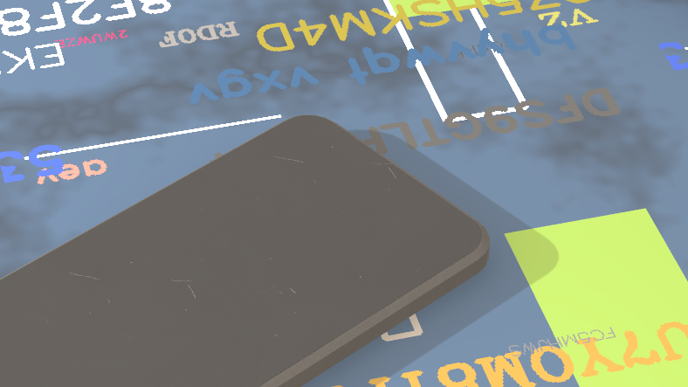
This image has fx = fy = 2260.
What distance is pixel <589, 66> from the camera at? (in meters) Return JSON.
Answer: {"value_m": 0.663}
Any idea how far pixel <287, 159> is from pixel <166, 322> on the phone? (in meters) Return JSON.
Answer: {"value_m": 0.071}
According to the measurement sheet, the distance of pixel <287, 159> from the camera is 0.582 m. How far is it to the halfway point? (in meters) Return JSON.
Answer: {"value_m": 0.291}
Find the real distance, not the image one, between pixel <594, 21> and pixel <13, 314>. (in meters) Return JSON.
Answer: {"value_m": 0.198}
